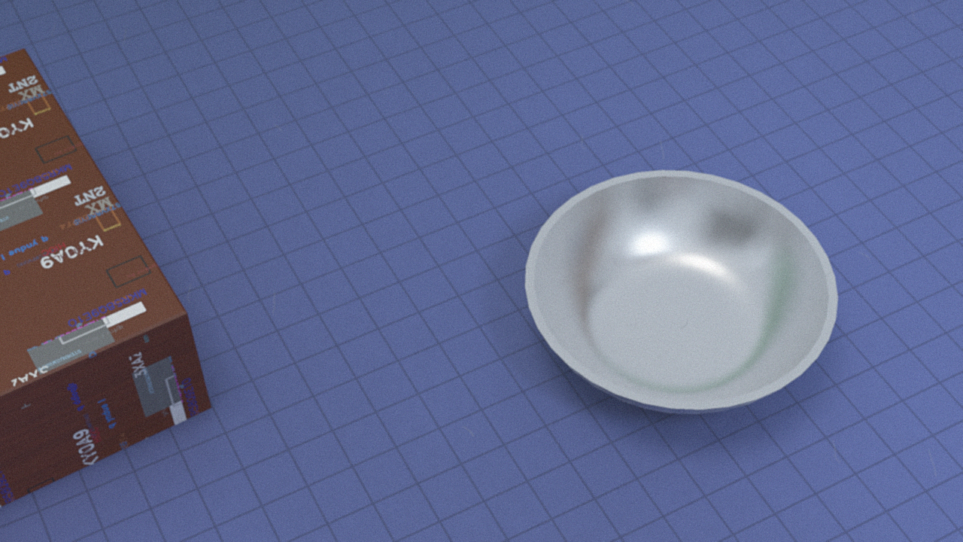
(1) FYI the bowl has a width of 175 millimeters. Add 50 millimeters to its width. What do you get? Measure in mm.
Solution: 225
